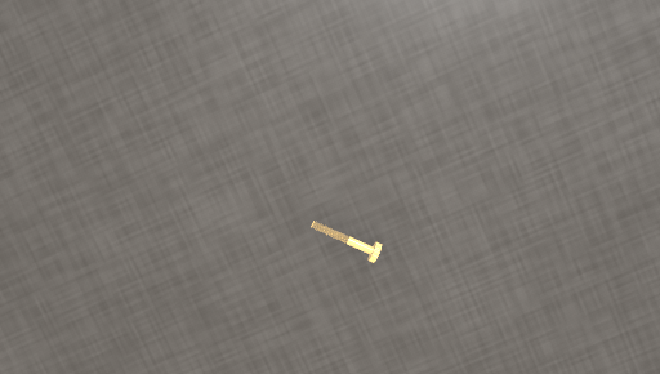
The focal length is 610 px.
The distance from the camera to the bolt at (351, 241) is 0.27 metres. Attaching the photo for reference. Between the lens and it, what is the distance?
0.27 metres

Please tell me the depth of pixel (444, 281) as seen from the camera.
Roughly 0.279 metres

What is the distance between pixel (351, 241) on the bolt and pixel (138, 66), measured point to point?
Roughly 0.122 metres

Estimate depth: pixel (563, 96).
Roughly 0.269 metres

